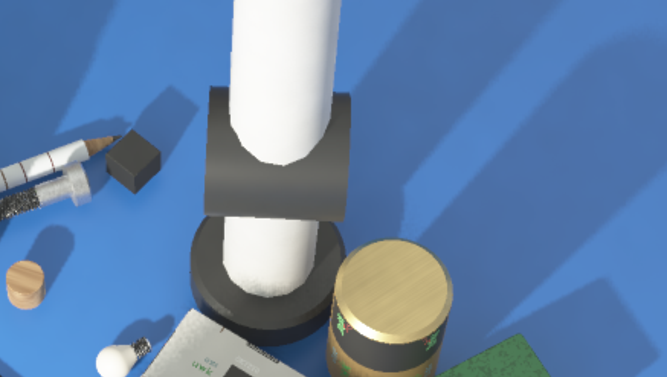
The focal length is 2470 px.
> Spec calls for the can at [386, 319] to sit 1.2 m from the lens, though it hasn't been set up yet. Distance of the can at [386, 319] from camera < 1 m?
no
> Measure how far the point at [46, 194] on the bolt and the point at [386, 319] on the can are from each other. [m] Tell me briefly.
Around 0.3 m, point to point.
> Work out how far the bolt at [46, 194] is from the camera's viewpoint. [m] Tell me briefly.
It's about 1.7 m away.
